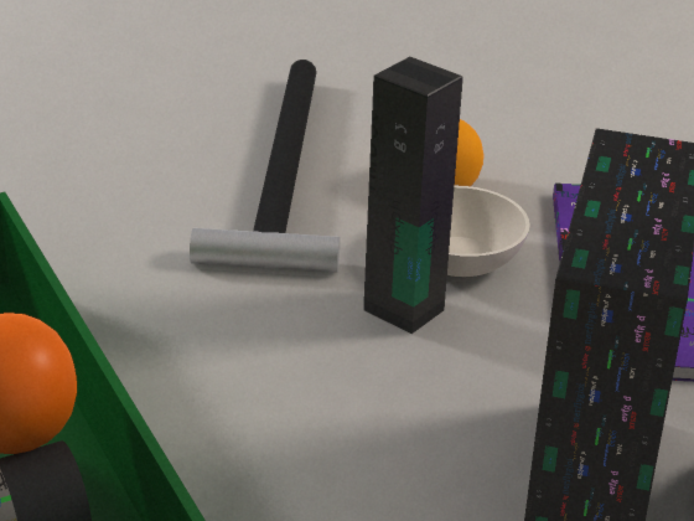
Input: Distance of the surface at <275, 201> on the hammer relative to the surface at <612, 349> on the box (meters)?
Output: Roughly 0.443 m.
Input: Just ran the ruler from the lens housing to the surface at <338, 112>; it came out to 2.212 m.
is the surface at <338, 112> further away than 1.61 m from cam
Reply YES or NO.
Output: YES.
